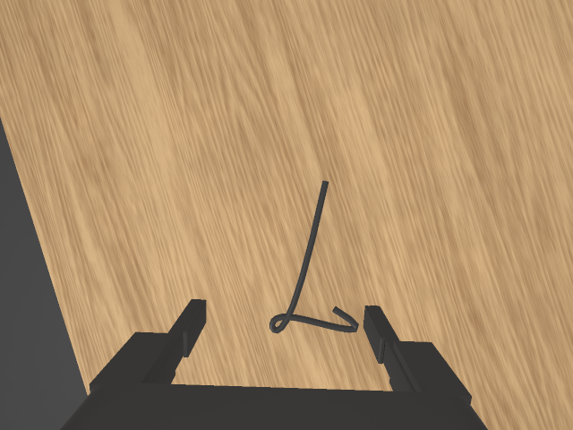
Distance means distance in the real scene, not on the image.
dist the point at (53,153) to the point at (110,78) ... 9.1 centimetres
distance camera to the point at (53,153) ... 30.5 centimetres
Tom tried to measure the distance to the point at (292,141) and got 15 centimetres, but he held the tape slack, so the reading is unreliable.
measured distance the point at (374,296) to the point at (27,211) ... 139.2 centimetres
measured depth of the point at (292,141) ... 26.6 centimetres
